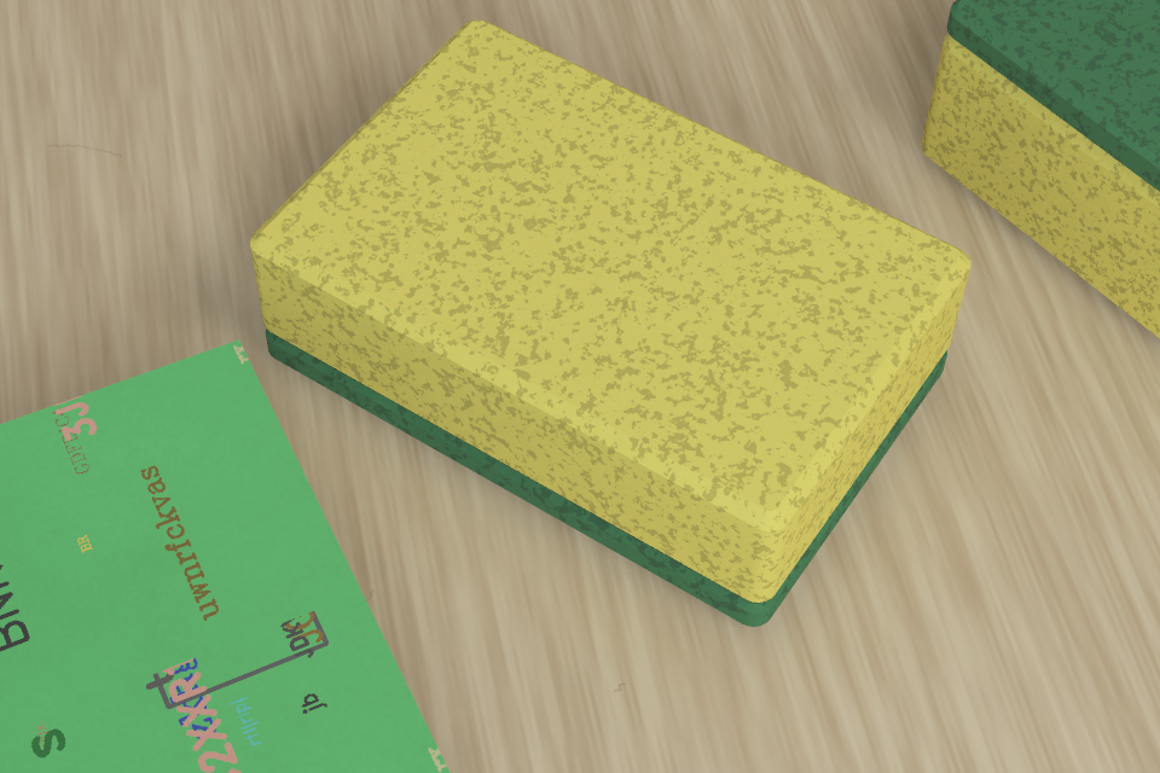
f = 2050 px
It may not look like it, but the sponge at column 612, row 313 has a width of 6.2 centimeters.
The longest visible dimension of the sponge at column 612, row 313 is 9.2 centimeters.
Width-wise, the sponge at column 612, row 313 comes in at 6.2 centimeters.
